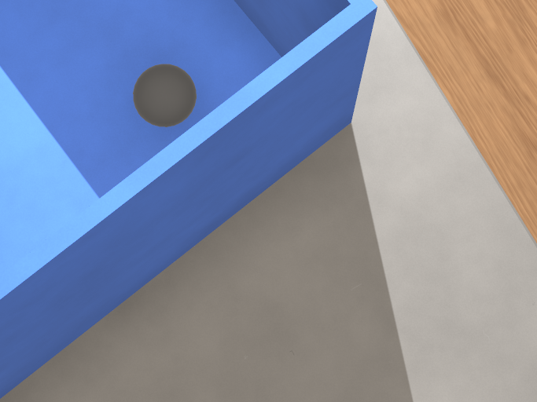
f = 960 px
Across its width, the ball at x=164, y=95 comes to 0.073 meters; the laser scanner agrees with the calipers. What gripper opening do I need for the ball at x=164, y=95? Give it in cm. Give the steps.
Actual size ~ 7.3 cm (from the question)
There's nothing to calculate: the width is 7.3 cm.
